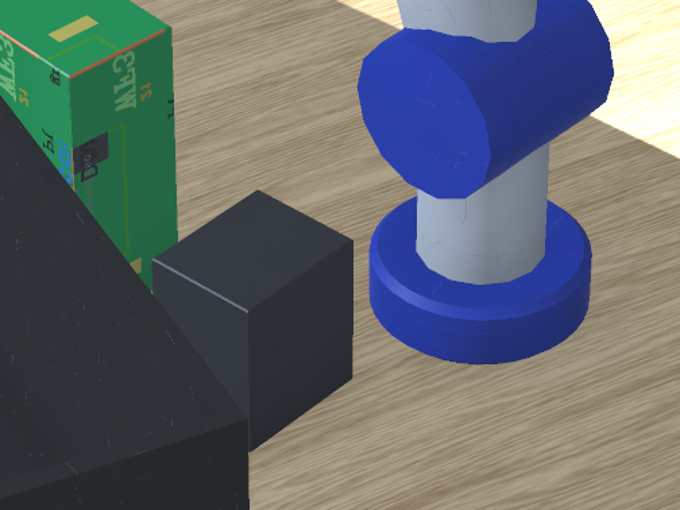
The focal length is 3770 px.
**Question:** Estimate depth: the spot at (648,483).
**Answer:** 1.78m

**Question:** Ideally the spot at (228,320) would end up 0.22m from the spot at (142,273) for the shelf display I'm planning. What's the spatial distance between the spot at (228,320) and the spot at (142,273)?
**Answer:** 0.14m

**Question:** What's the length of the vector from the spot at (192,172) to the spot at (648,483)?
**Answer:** 0.33m

